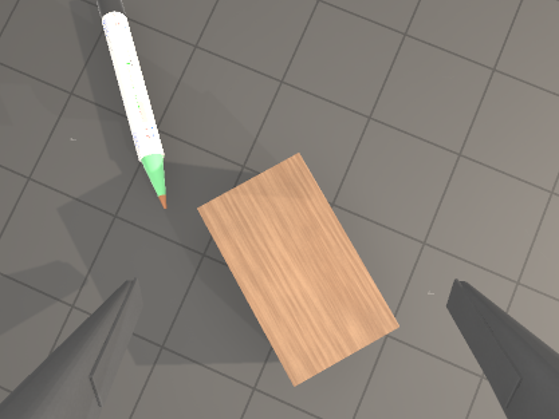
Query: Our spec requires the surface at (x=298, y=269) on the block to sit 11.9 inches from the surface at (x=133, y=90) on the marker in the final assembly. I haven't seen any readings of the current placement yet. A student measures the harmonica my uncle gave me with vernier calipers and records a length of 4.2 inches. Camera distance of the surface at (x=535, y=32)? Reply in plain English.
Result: It's 10.2 inches away.
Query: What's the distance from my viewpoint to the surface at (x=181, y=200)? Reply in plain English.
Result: It's roughly 9.4 inches from the lens.
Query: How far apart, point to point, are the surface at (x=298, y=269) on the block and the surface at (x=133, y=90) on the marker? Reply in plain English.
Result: Just about 5.6 inches.
